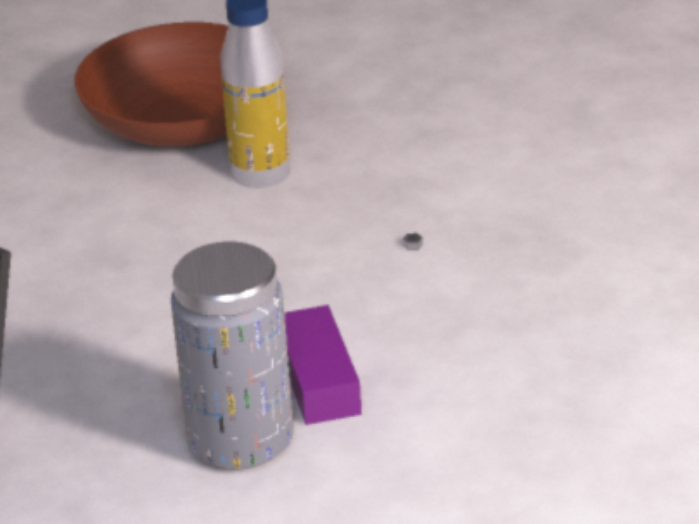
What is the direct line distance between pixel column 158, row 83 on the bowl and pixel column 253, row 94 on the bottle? Roughly 0.6 feet.
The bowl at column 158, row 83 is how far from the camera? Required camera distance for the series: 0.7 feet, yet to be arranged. Roughly 6.1 feet.
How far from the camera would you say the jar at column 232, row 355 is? Roughly 4.6 feet.
